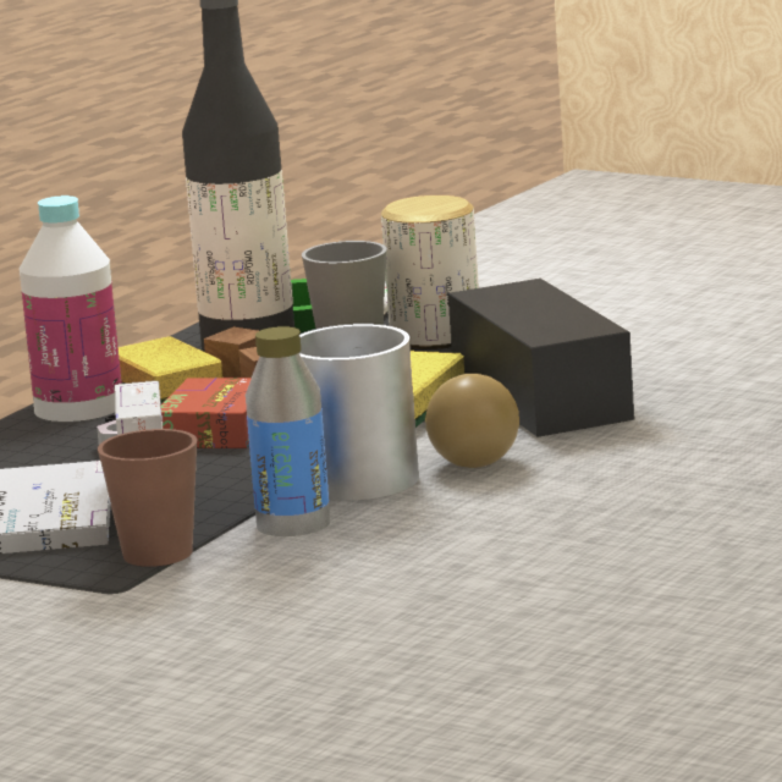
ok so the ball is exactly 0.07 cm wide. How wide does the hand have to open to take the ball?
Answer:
0.07 cm can't be right. It looks like about 0.07 metres.
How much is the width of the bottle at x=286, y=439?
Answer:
0.05 metres
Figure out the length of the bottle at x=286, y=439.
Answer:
0.14 metres
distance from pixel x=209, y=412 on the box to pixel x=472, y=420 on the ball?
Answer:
0.22 metres
